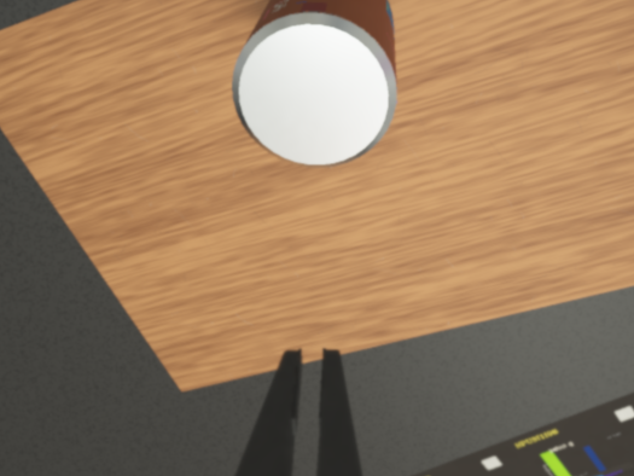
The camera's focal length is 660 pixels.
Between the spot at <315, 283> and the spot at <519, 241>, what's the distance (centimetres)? approximately 15 centimeters
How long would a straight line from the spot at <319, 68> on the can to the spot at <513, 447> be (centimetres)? approximately 149 centimeters
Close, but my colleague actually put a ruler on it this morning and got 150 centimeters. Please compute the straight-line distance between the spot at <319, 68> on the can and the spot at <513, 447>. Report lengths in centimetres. 150 centimeters
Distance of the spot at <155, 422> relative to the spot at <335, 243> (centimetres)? approximately 25.3 centimeters
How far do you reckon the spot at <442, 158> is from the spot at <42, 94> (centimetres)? approximately 25.9 centimeters
